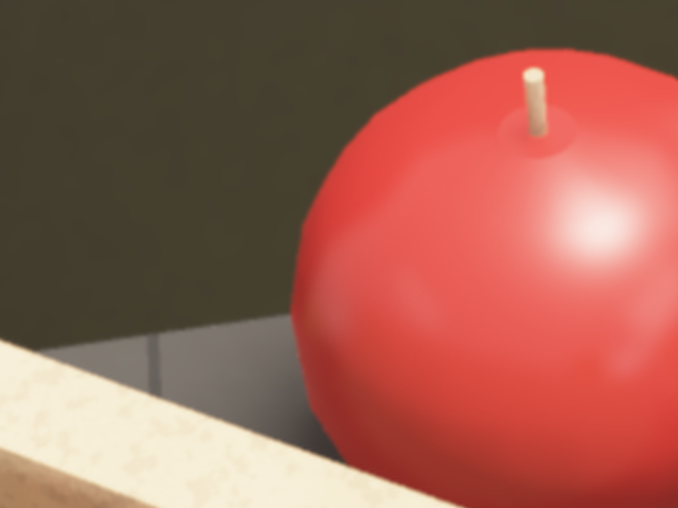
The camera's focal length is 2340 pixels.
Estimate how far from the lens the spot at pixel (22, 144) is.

~0.768m

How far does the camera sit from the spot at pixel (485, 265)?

~0.308m

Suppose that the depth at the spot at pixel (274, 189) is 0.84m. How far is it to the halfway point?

0.42m

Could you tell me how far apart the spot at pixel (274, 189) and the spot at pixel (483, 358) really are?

~0.518m

